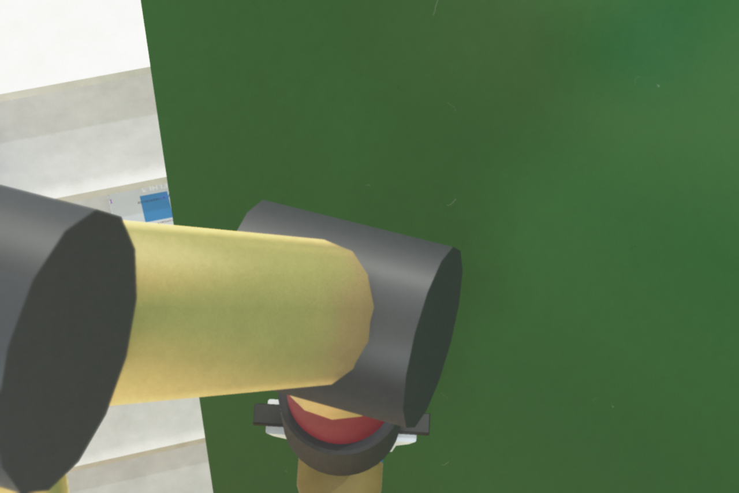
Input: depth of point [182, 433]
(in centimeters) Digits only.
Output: 202.3
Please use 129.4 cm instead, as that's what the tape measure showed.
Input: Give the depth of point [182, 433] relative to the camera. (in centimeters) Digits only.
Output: 129.4
